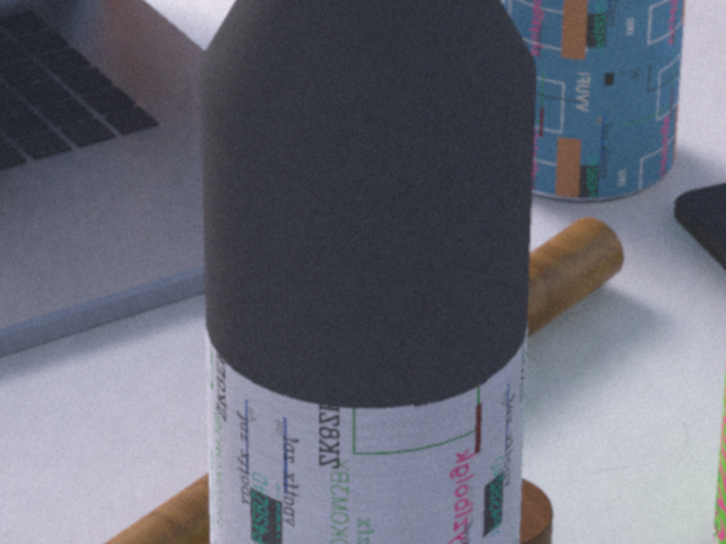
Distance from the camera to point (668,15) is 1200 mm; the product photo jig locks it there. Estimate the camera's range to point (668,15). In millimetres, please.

1200 mm

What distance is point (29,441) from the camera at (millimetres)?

~1098 mm

